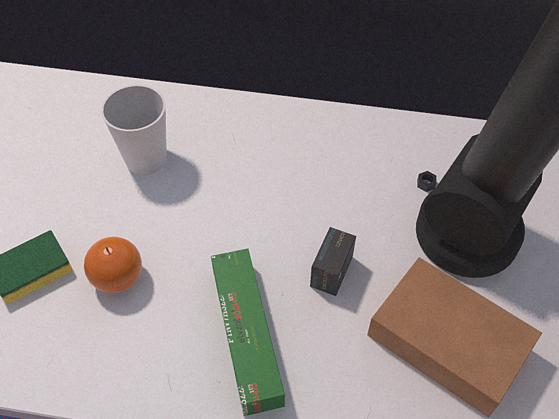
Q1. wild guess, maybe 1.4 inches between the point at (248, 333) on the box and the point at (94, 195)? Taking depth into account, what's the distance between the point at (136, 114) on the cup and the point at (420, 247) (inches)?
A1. 17.8 inches

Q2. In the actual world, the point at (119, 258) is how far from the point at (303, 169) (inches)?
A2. 12.4 inches

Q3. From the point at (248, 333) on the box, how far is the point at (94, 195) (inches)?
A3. 13.1 inches

